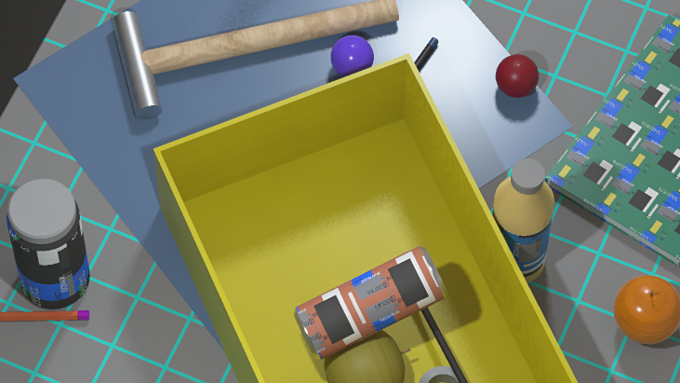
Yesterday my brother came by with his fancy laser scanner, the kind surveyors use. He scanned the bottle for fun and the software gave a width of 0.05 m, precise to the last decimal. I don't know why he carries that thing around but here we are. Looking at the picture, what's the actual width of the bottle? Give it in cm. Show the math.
Actual span ≈ 5.0 cm, as given
No estimate is needed, so the answer is 5.0 cm.
